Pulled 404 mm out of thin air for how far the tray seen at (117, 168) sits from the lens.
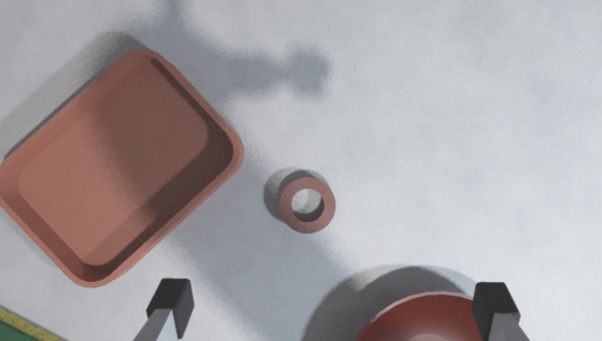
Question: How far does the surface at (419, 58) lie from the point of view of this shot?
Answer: 456 mm

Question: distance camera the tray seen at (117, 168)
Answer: 456 mm

